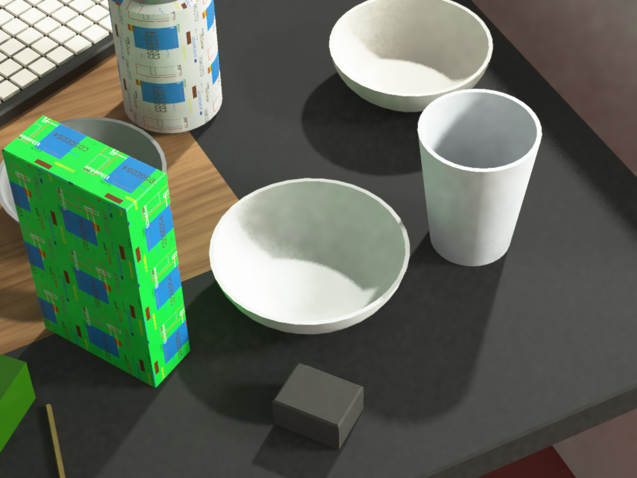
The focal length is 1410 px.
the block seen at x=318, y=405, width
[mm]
52mm
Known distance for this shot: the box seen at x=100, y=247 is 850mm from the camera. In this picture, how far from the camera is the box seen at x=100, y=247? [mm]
850mm
